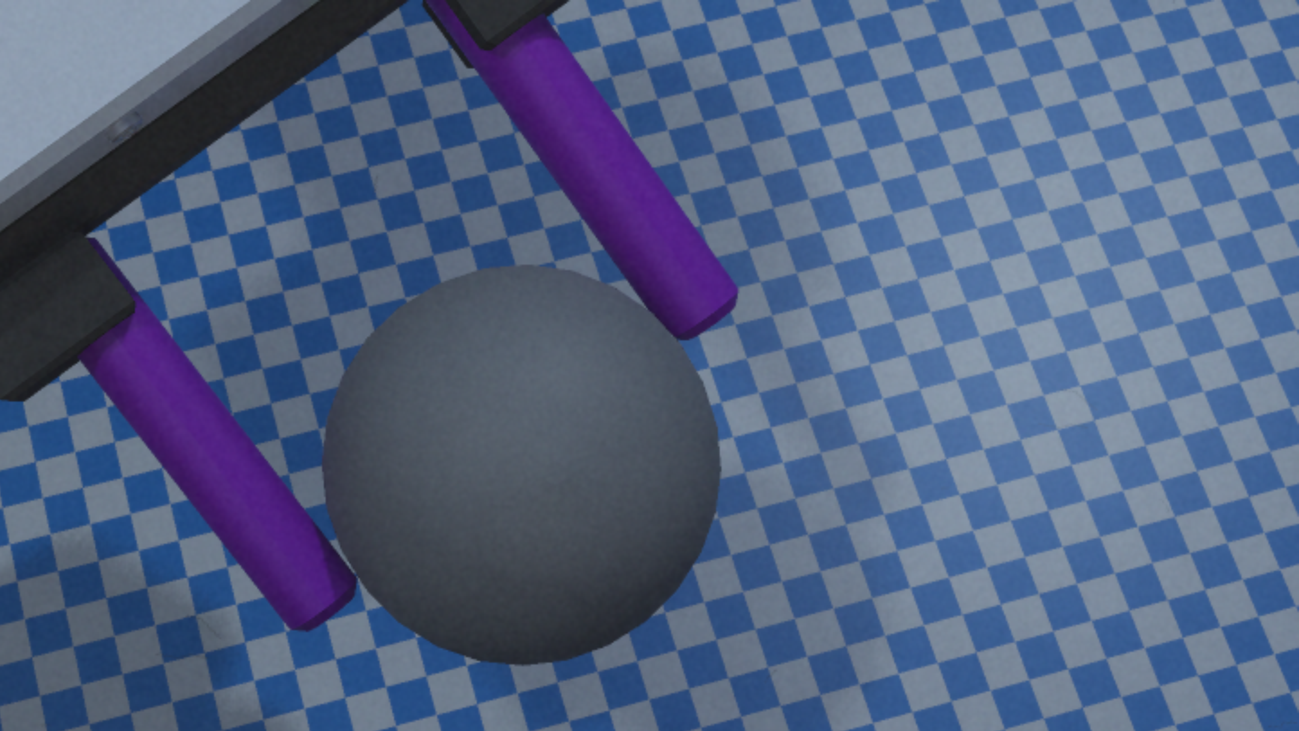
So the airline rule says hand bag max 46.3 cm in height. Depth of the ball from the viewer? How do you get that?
Real size ≈ 5.4 cm
Edges: (381, 324), (661, 604)
Apparent size = √((661 − 381)² + (604 − 324)²) = 396 px
Focal length ≈ 1990 px
Depth = focal length × real size ÷ apparent size = 1990 × 5.4 ÷ 396 = 27.1 cm
